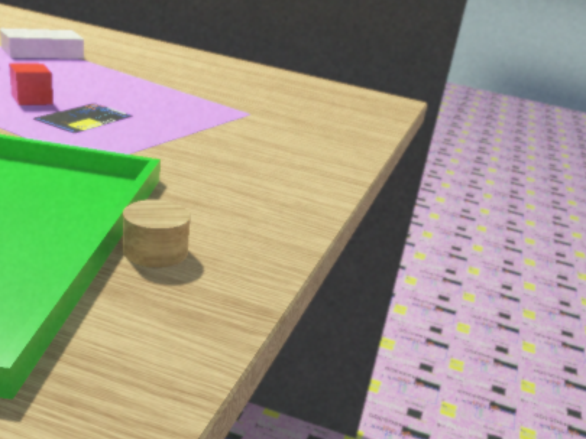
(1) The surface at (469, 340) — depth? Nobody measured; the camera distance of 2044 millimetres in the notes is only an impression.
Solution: 1793 millimetres
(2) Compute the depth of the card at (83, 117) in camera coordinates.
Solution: 662 millimetres
